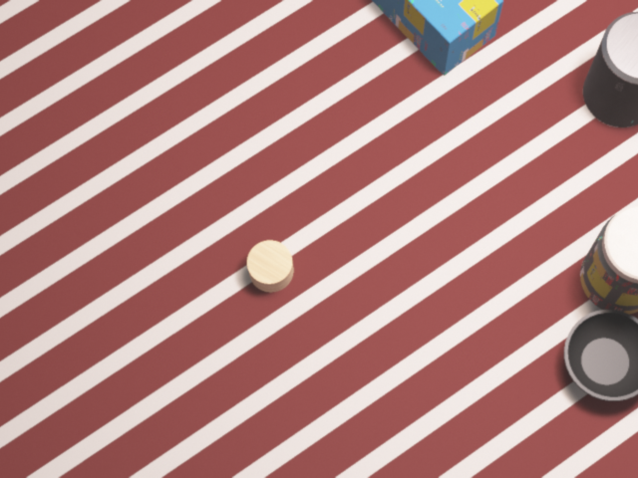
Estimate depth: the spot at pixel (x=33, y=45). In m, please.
1.334 m
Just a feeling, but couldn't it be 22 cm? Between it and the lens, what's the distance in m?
1.334 m
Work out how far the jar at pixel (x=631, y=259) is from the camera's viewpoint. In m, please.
1.132 m
